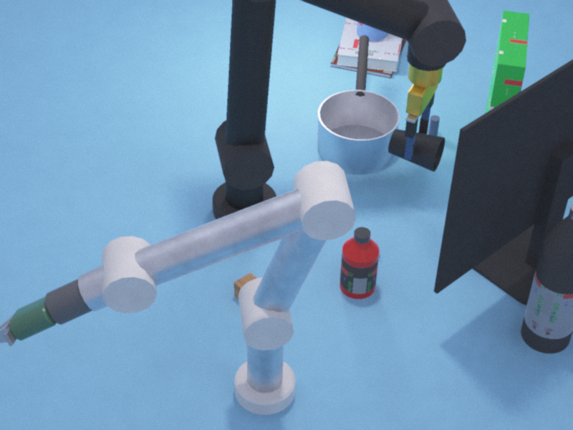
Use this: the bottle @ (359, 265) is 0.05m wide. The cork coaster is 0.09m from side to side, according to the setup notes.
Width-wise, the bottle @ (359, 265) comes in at 0.05m.
